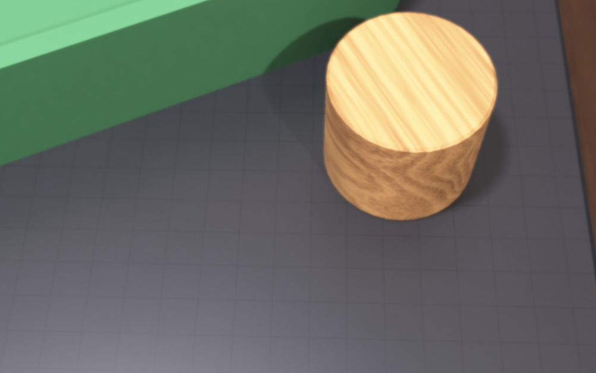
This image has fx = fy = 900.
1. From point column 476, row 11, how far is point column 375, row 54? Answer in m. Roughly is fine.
As the crow flies, point column 476, row 11 to point column 375, row 54 is 0.07 meters.
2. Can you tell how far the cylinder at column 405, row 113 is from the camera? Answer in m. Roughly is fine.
The cylinder at column 405, row 113 has a depth from the camera of 0.24 meters.
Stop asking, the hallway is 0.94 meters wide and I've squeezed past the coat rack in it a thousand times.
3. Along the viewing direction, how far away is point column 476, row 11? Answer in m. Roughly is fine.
In camera coordinates, point column 476, row 11 has a depth of 0.3 meters.
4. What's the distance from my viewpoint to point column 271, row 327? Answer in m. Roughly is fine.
The scene depth at point column 271, row 327 is 0.25 meters.
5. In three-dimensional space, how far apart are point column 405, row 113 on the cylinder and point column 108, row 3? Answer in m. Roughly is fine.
The segment joining point column 405, row 113 on the cylinder and point column 108, row 3 has a length of 0.12 meters.
